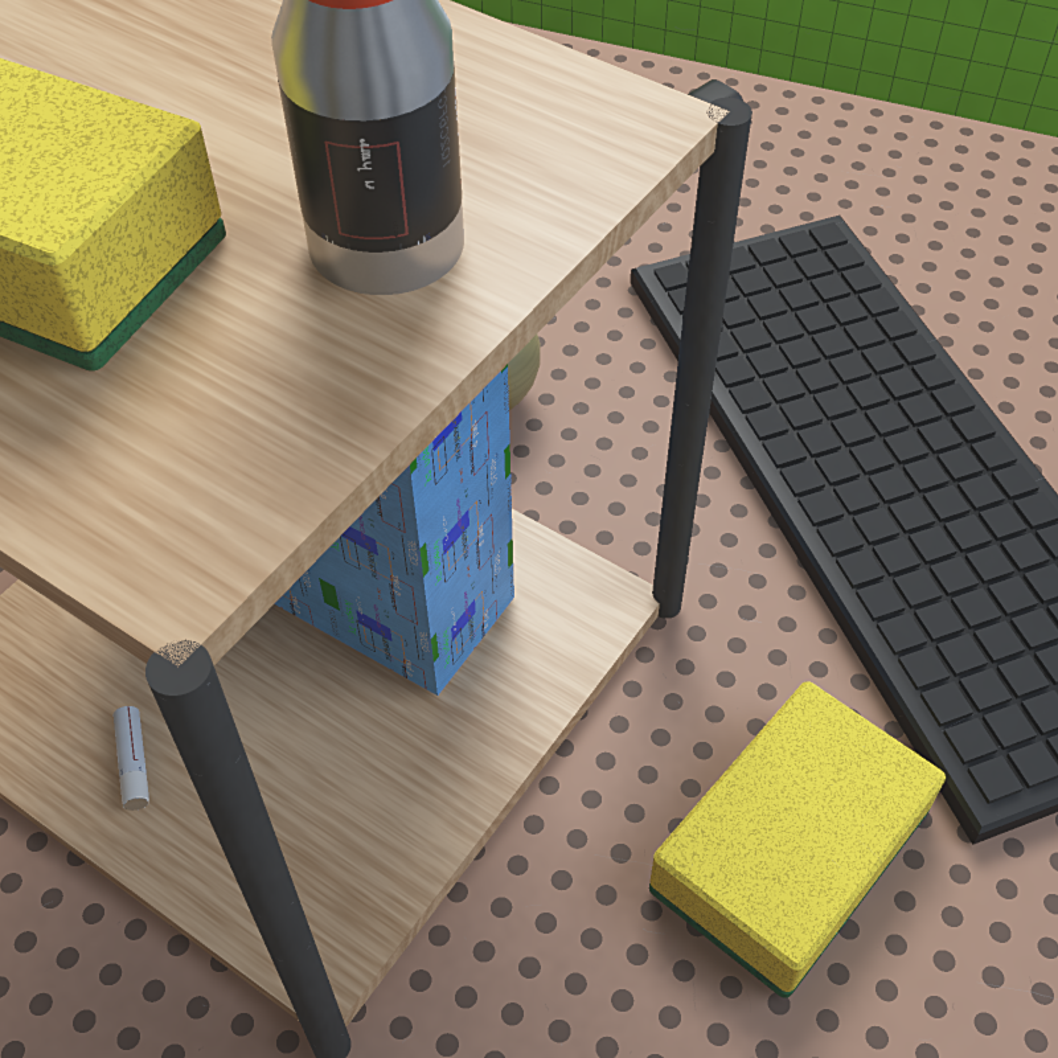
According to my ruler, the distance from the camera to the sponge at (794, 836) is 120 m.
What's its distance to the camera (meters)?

120 m can't be right. It looks like about 0.522 m.

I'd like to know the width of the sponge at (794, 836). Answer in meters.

Approximately 0.07 m

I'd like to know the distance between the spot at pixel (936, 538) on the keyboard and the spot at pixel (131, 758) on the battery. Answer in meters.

Approximately 0.369 m

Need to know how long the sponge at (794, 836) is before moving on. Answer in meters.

Approximately 0.109 m

